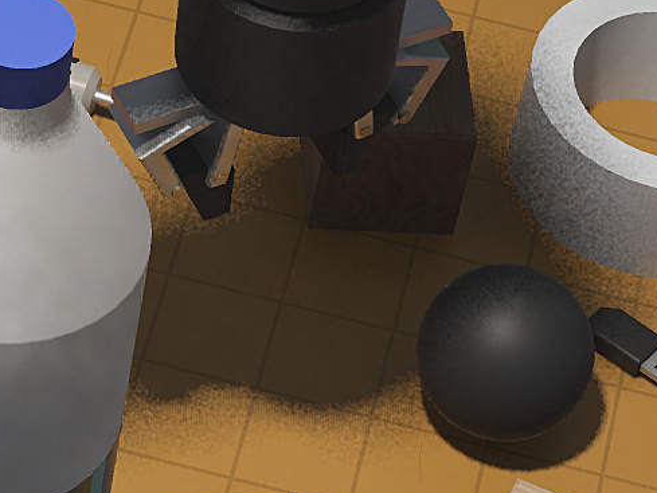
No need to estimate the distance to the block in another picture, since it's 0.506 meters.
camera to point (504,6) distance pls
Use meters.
1.469 meters
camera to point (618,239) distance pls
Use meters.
1.374 meters
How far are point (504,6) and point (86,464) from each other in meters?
0.439 meters
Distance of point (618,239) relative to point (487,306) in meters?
0.107 meters
